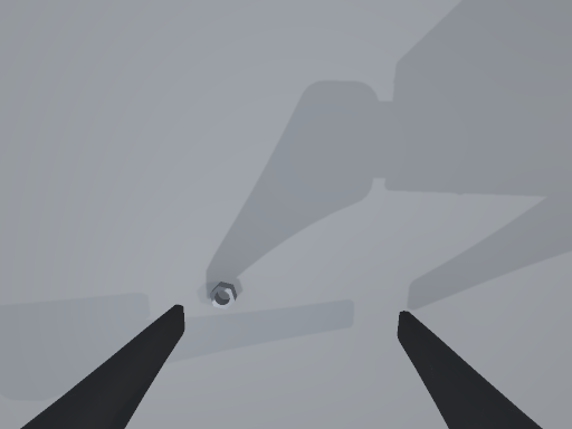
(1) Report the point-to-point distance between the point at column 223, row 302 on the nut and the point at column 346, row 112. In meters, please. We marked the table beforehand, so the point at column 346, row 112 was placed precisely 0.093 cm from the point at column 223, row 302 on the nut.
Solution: Roughly 0.093 m. The 0.093 cm figure must have the wrong number or unit.
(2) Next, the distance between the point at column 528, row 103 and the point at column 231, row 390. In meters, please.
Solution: 0.172 m
